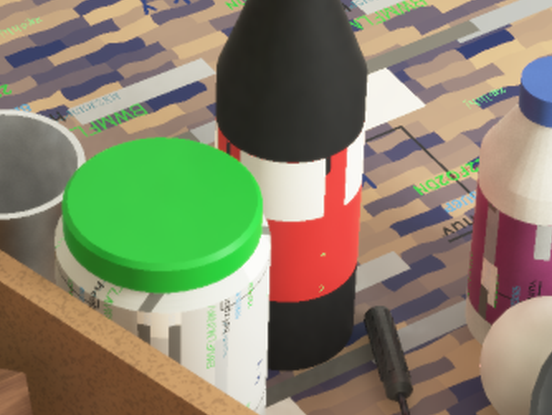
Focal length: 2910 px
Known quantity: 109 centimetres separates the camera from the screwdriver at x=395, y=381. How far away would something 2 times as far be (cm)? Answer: 218 centimetres
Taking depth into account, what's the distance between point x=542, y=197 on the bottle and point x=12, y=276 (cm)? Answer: 20 centimetres
